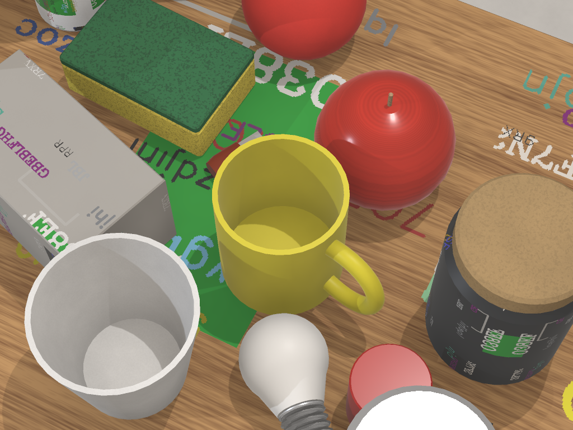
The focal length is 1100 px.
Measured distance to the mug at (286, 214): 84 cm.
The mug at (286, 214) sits 84 cm from the camera.
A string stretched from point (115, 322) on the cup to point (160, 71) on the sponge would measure 20 cm.
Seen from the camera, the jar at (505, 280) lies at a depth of 66 cm.
